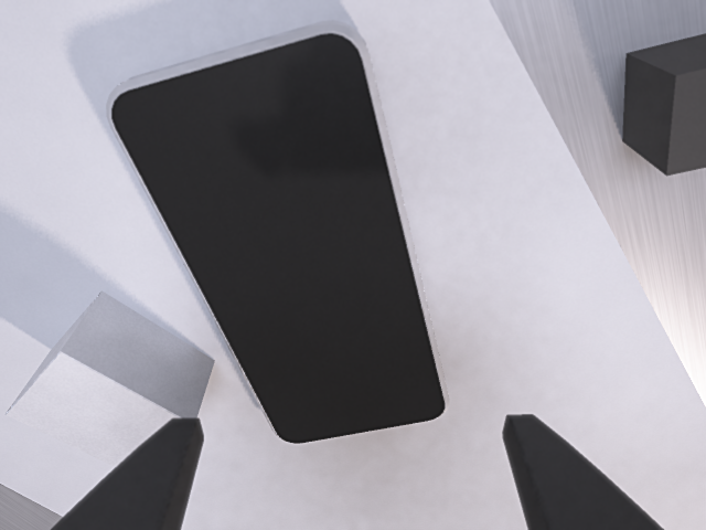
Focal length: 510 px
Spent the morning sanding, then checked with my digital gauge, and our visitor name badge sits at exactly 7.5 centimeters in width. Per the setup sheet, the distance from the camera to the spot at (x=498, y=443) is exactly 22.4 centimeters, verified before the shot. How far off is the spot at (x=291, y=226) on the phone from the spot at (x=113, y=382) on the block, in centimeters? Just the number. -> 7.4
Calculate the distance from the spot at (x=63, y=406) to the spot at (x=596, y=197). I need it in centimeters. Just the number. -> 18.3
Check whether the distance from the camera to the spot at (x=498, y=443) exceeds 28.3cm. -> No
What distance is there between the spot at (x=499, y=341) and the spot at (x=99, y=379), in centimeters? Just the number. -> 13.8
